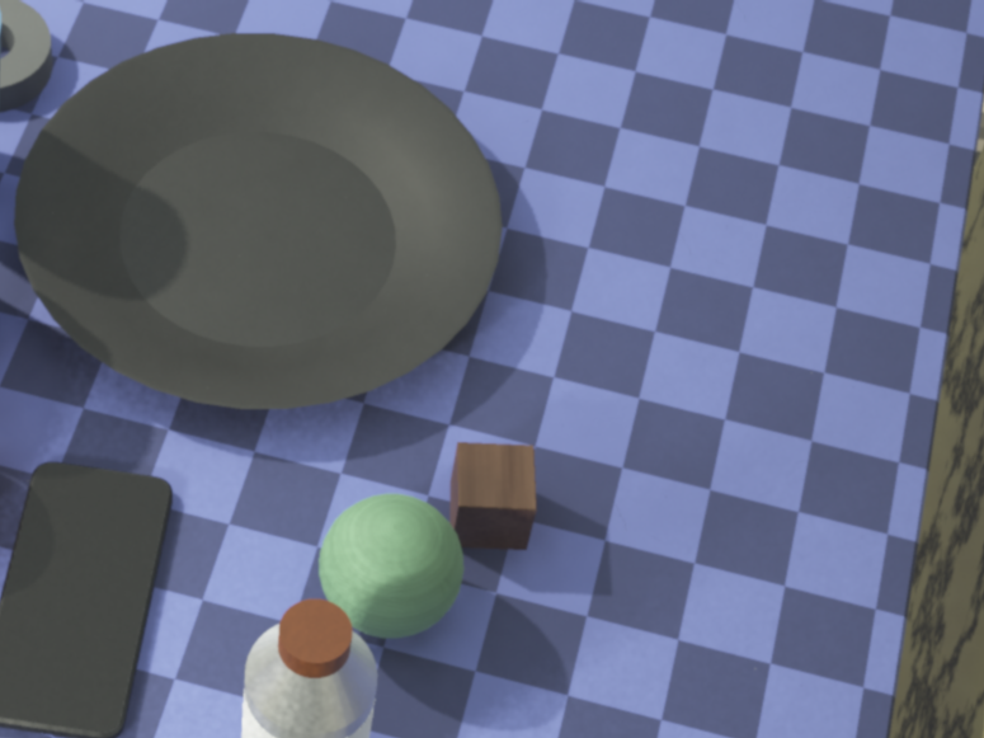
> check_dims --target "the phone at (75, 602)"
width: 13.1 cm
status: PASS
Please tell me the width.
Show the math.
Physical span = 13.1 cm (given)
Answer: 13.1 cm
